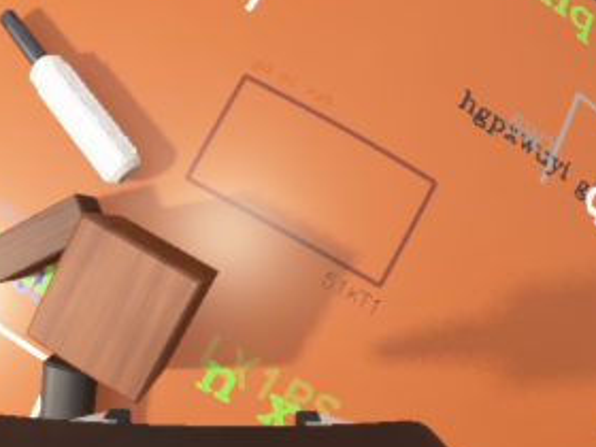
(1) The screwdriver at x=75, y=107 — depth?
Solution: ~0.214 m
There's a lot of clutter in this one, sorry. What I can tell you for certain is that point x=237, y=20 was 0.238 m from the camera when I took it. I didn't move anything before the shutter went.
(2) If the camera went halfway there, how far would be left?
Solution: 0.119 m
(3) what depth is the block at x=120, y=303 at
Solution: ~0.178 m
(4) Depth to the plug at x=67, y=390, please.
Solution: ~0.201 m
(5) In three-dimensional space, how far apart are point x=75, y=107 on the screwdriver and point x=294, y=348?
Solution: ~0.154 m
